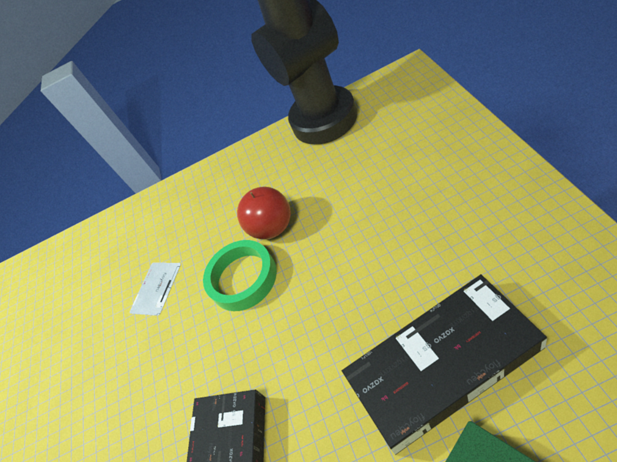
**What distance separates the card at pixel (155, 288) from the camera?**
27.1 inches

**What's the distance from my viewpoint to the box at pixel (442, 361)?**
18.4 inches

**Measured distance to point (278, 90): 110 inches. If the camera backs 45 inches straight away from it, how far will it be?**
155 inches

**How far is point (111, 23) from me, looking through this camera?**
168 inches

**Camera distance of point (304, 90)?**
30.1 inches

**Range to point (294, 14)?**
25.8 inches

